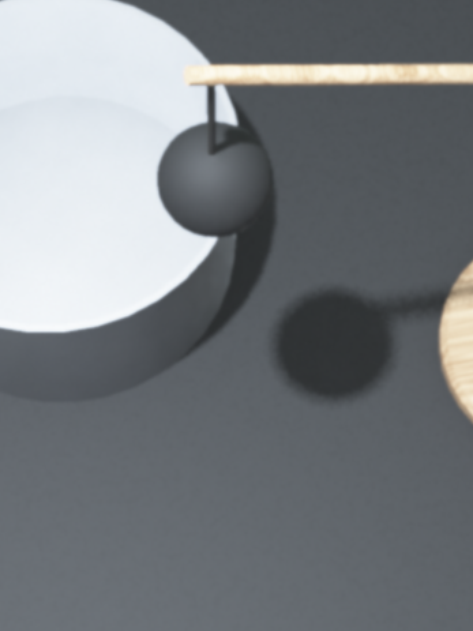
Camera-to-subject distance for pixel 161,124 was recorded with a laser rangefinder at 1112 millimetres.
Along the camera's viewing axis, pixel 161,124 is 1112 millimetres out.
